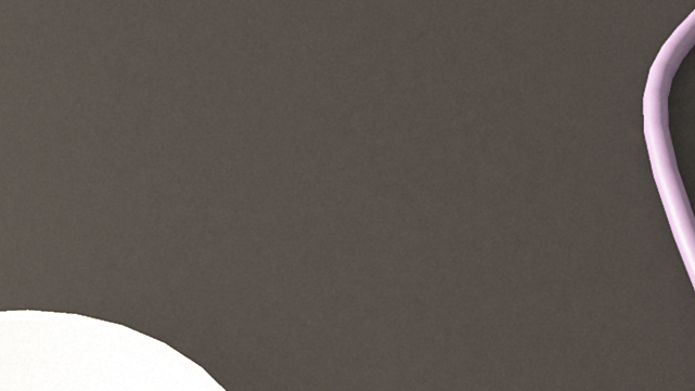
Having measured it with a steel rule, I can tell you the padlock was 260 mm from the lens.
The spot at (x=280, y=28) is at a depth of 776 mm.
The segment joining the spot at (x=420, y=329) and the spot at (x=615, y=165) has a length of 74 mm.
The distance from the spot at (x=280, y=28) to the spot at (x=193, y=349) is 119 mm.
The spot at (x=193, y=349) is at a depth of 698 mm.
